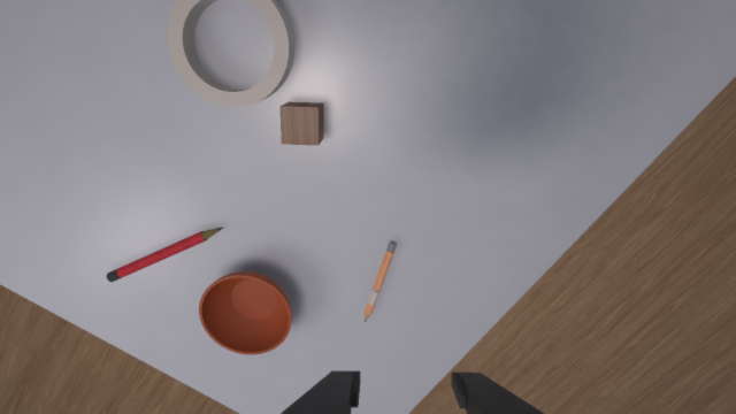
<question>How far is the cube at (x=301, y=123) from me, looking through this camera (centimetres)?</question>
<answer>36.2cm</answer>
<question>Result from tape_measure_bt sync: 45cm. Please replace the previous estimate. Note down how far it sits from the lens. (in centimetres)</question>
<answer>45cm</answer>
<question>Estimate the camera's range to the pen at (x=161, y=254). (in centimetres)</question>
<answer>54.1cm</answer>
